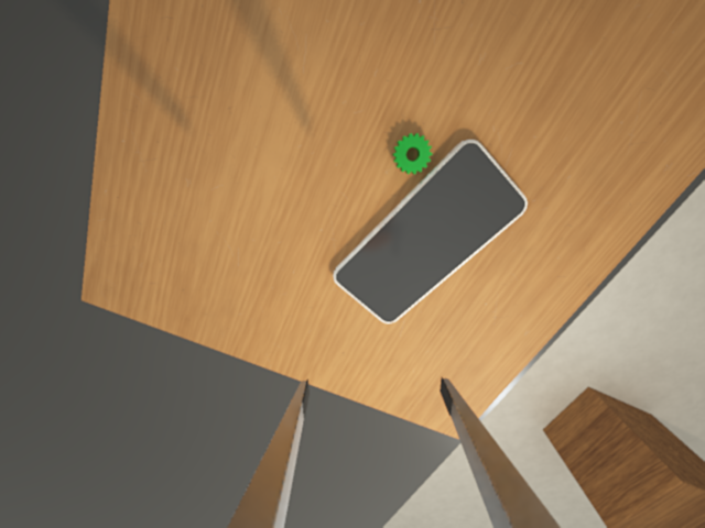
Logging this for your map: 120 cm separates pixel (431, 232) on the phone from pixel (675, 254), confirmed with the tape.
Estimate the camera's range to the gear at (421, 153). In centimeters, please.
approx. 14.7 cm
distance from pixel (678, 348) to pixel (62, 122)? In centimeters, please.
approx. 162.9 cm
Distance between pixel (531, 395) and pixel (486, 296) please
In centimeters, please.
approx. 121.4 cm
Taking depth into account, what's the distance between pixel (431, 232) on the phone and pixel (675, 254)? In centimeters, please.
120 cm
